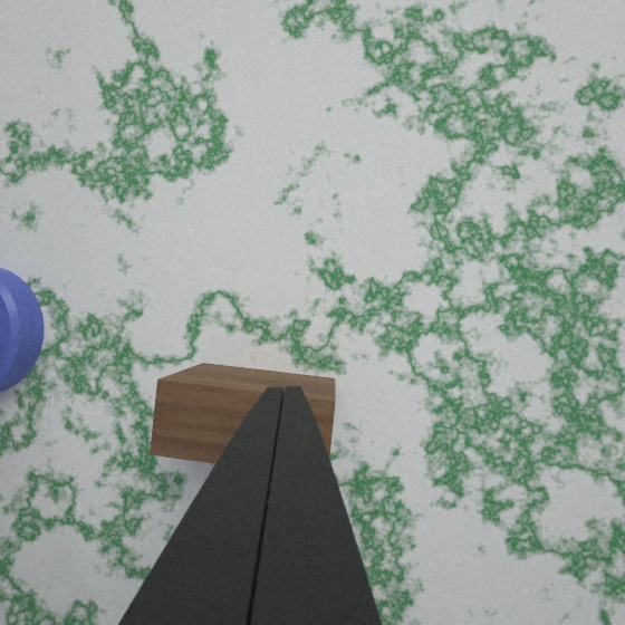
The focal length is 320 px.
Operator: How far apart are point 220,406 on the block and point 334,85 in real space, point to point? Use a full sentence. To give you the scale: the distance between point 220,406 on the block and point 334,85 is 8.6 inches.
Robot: Between point 220,406 on the block and point 334,85, the distance is 8.6 inches.
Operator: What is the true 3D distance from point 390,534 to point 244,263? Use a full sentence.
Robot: The straight-line distance between point 390,534 and point 244,263 is 8.1 inches.
